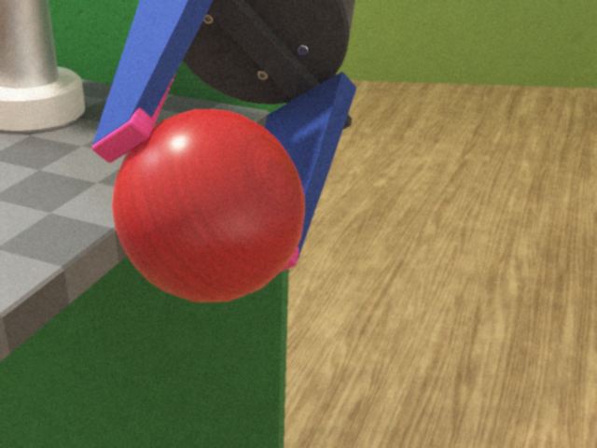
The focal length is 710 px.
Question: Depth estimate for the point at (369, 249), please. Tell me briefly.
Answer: The distance from the camera to the point at (369, 249) is 2032 mm.

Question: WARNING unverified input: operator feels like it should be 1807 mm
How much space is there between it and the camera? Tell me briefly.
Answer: The point at (369, 249) is at a depth of 2032 mm.

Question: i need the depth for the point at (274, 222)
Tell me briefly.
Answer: The camera is separated from the point at (274, 222) by 207 mm.

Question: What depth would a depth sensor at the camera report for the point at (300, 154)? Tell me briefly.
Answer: Along the camera's viewing axis, the point at (300, 154) is 278 mm out.

